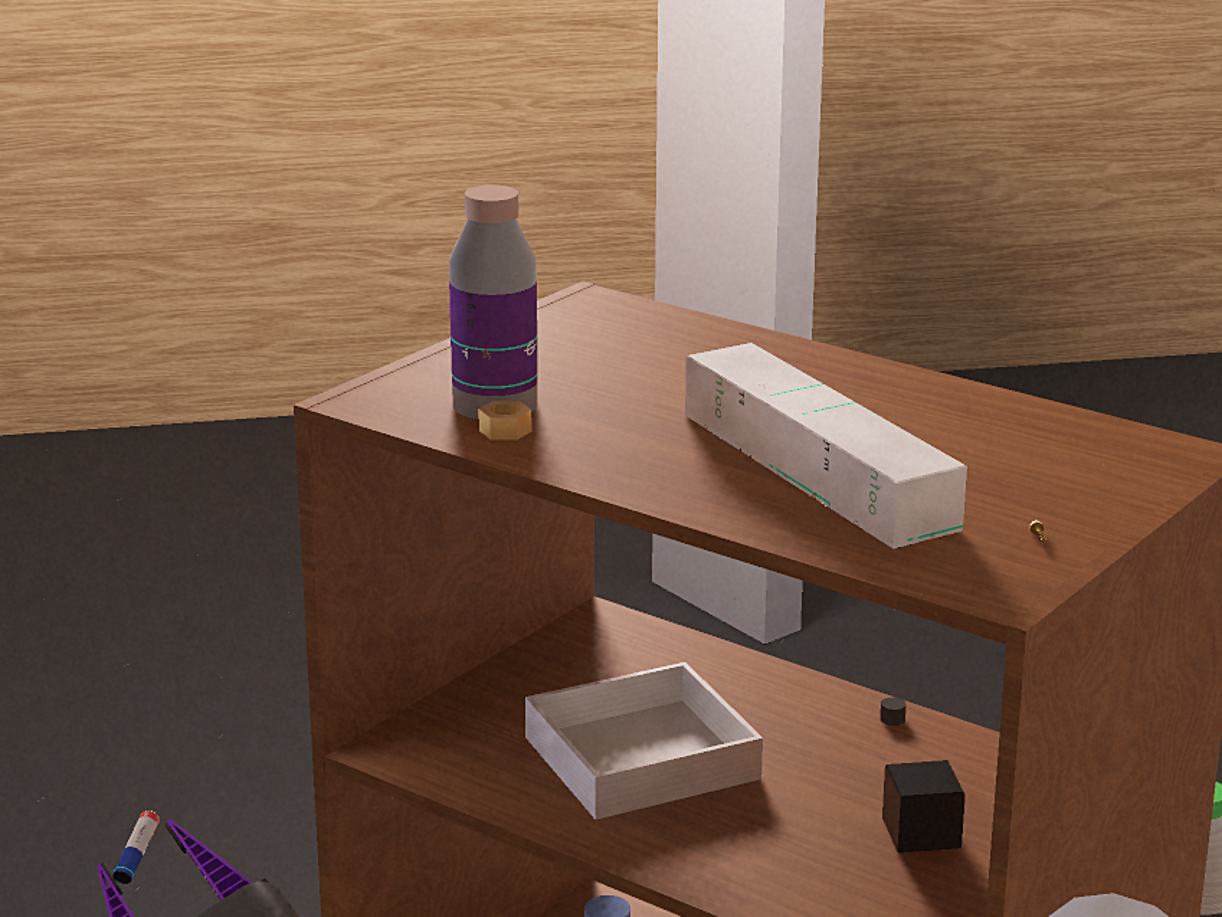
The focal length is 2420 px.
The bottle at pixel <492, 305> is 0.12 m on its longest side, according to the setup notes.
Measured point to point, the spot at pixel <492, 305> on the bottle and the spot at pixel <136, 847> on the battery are 0.35 m apart.
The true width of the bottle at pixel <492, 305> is 0.05 m.
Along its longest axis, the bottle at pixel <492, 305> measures 0.12 m.
